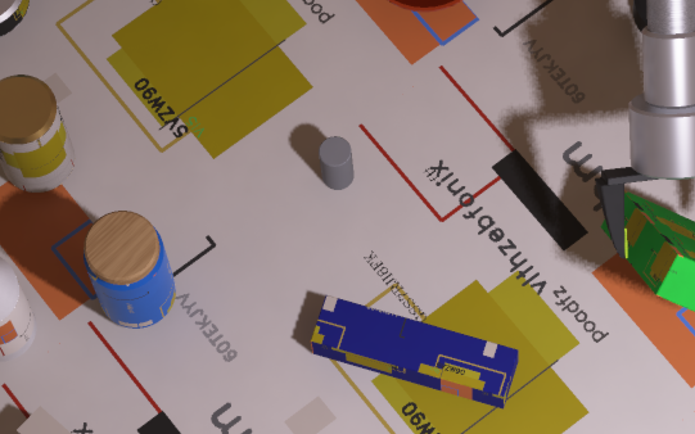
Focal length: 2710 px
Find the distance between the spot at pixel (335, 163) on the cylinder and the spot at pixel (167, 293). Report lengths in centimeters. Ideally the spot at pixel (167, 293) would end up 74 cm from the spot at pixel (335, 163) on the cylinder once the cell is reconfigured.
about 19 cm
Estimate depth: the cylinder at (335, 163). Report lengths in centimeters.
about 240 cm
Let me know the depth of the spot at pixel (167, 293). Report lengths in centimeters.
about 238 cm
